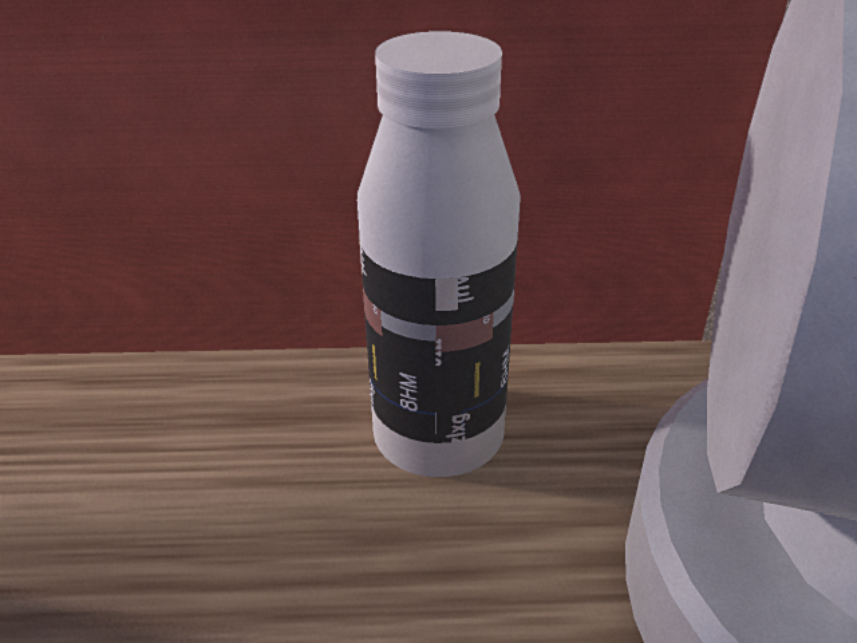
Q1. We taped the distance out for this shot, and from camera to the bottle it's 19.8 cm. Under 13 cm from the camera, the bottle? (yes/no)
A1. no

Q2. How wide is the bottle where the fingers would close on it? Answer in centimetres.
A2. approx. 4.1 cm

